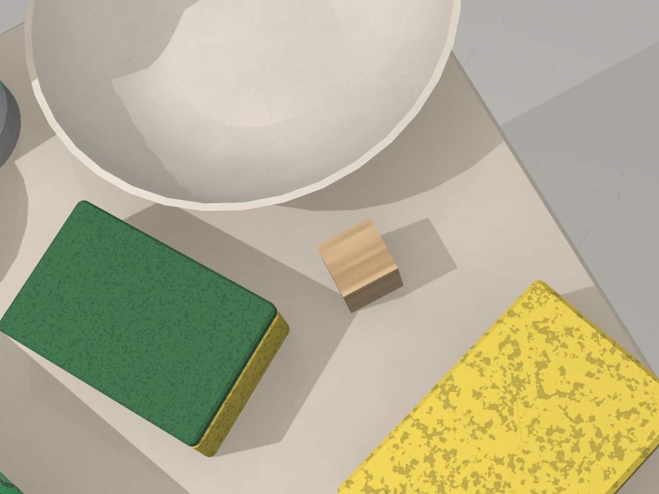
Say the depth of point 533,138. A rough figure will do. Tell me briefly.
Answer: The distance from the camera to point 533,138 is 47 inches.
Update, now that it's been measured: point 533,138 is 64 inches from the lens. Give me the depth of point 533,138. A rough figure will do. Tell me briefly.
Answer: The depth of point 533,138 is 64 inches.
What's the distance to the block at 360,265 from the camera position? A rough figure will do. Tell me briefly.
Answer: Relative to the camera, the block at 360,265 sits at a depth of 24 inches.
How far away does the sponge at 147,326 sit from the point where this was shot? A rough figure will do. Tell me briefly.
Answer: The sponge at 147,326 is at a depth of 23 inches.
